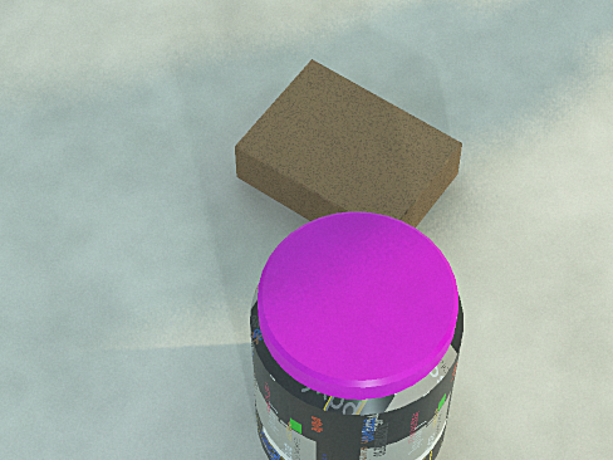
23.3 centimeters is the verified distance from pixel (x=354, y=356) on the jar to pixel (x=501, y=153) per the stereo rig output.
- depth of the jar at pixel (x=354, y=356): 62.4 centimeters
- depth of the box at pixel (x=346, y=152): 78.6 centimeters
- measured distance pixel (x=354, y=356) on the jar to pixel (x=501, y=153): 23.3 centimeters
